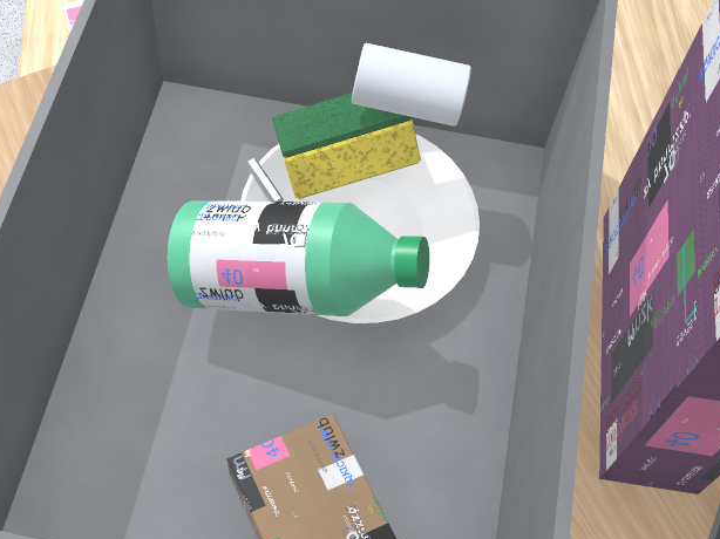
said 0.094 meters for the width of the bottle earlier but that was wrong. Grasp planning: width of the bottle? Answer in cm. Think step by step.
Depth ≈ 60.9 cm
Endpoints: (296, 313), (300, 202)
Span in pixels = √((300 - 296)² + (313 - 202)²) = 111 px
Focal length ≈ 1030 px
Physical span = depth × span in pixels / focal length = 60.9 × 111 / 1030 = 6.6 cm
